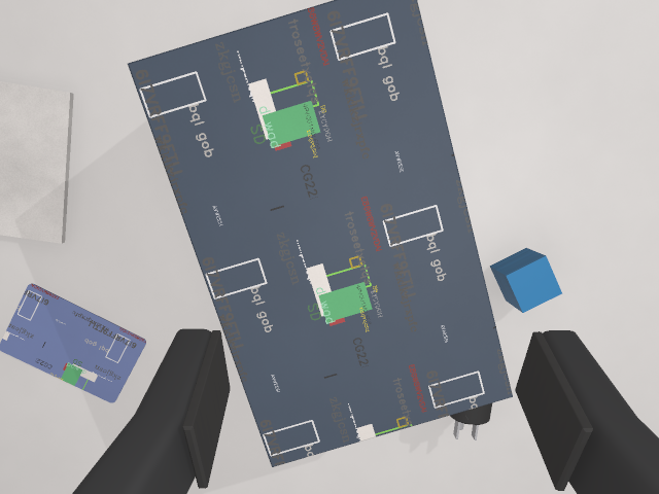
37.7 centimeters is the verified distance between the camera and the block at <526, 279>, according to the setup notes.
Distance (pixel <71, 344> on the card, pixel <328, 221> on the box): 27.3 centimeters
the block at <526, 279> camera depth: 37.7 centimeters
